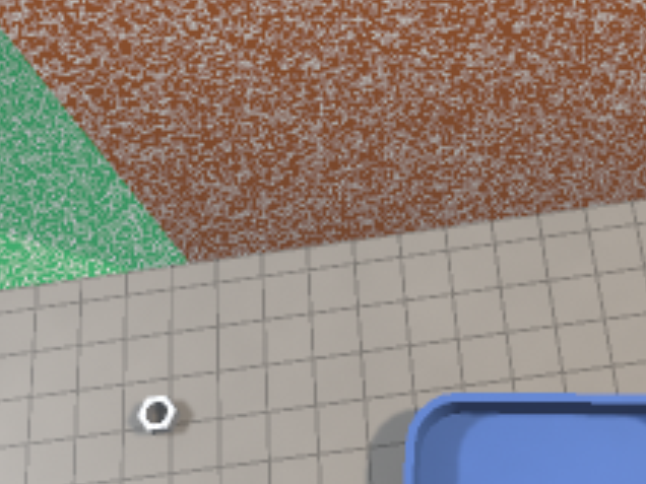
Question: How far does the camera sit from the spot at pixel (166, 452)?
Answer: ~436 mm

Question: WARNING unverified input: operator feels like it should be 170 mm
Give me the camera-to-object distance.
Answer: ~436 mm

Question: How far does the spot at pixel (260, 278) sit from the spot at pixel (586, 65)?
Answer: ~594 mm

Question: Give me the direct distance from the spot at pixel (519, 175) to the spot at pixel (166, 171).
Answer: ~354 mm

